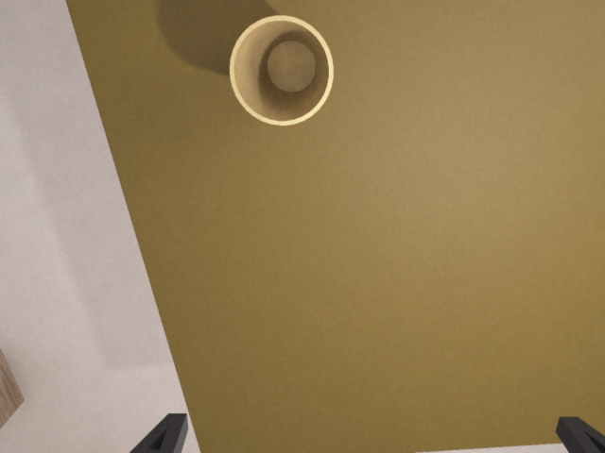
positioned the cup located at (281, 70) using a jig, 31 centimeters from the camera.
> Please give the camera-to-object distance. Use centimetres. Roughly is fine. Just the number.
31
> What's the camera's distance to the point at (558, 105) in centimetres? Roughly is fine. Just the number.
31
